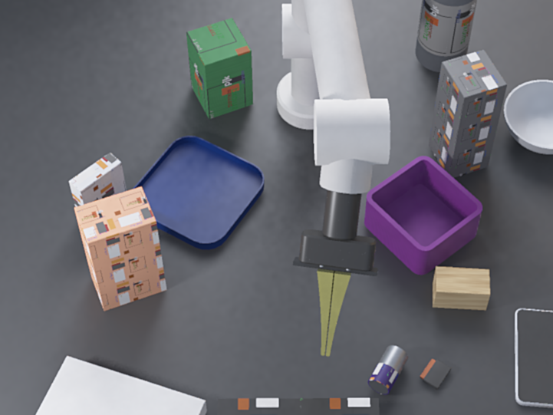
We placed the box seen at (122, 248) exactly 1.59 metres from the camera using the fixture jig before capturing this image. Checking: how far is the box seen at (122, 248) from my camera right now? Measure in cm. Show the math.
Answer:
Depth ≈ 159.0 cm (from the question)
There's nothing to calculate: the depth is 159.0 cm.
